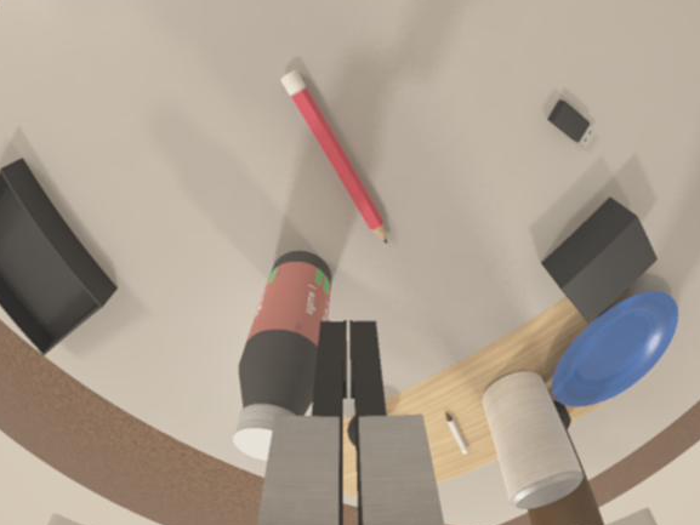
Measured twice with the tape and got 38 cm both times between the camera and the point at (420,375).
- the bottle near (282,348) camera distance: 20.3 cm.
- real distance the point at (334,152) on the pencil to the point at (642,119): 27.3 cm.
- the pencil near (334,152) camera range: 24.6 cm.
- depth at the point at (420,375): 38 cm.
